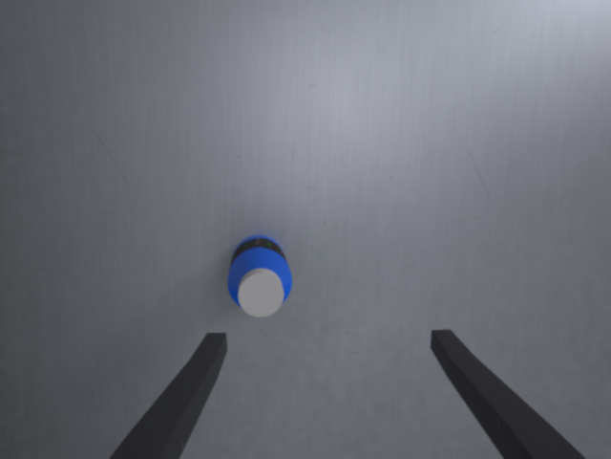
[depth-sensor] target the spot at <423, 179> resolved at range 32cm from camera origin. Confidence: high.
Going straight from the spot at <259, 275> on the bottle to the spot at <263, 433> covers 19.2cm.
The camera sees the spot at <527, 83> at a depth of 32cm.
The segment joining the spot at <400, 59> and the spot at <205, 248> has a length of 21.7cm.
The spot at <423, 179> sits 32cm from the camera.
